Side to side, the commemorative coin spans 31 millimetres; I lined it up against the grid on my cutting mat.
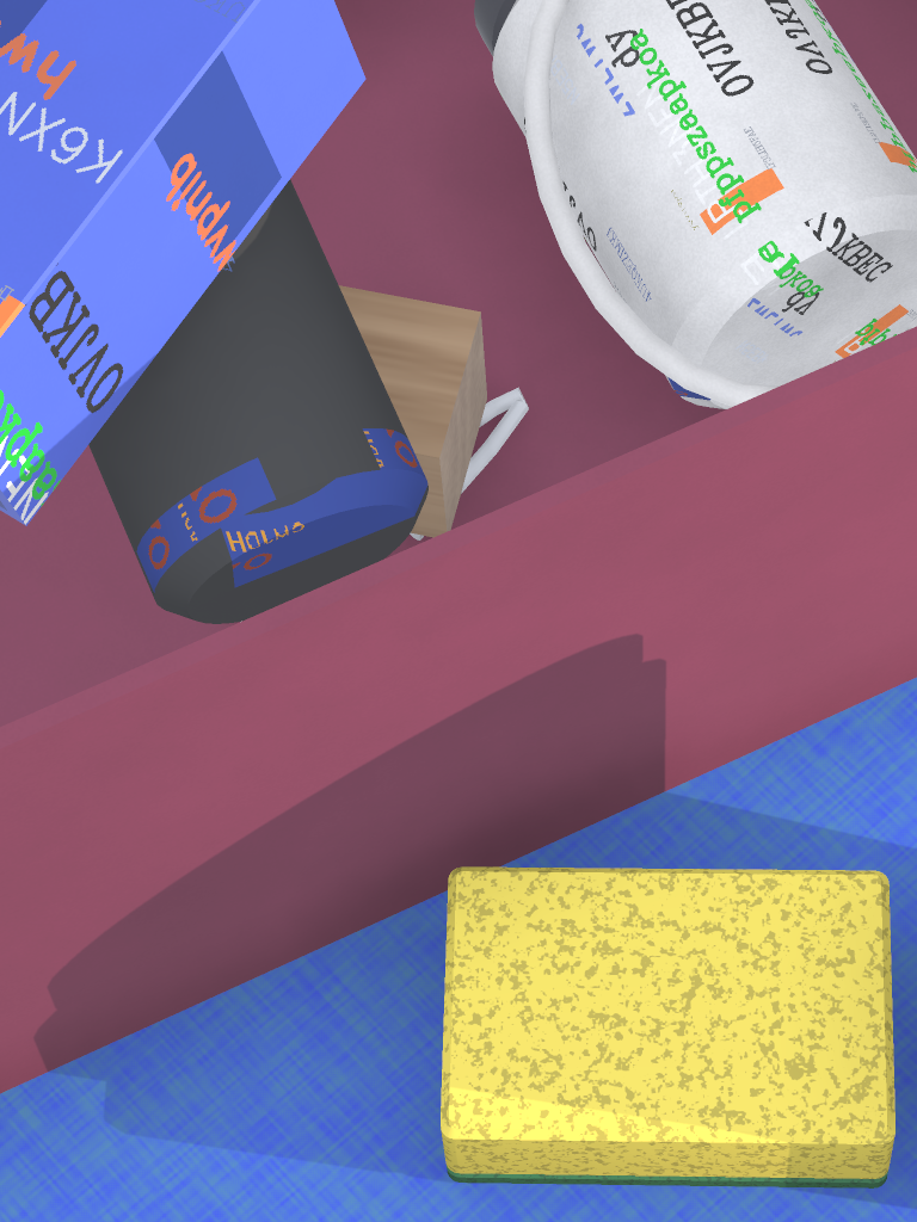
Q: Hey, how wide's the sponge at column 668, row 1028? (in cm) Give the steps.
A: Distance ≈ 86.5 cm
Opposite edges: (667, 1183), (670, 868)
Apparent span = √((670 - 667)² + (1183 - 868)²) = 315 px
Focal length ≈ 3680 px
Actual span = distance · apparent span / focal length = 86.5 · 315 / 3680 = 7.4 cm
